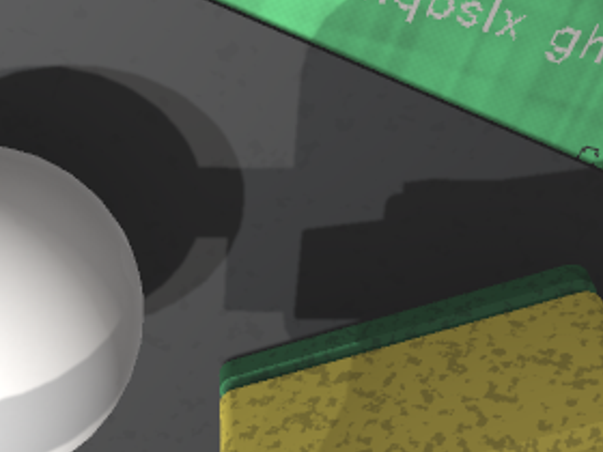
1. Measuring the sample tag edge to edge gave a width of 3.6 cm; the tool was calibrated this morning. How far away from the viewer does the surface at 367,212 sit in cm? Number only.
16.2
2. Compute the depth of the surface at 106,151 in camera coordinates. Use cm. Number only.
15.2
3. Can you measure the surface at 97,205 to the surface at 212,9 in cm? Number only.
3.1
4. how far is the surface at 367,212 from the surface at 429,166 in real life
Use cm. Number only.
1.2
